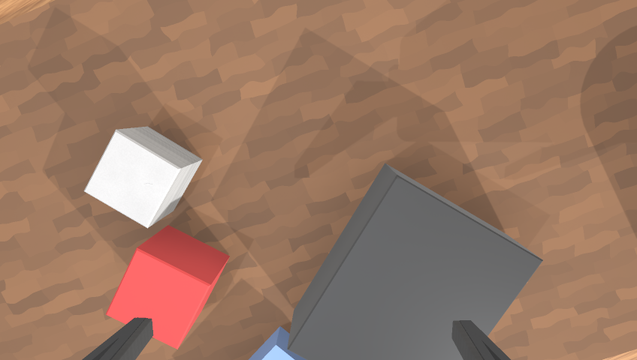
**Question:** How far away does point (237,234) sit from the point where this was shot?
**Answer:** 26.4 cm

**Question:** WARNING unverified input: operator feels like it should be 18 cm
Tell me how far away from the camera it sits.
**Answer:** 26.4 cm

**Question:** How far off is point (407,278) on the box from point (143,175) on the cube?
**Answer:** 15.5 cm

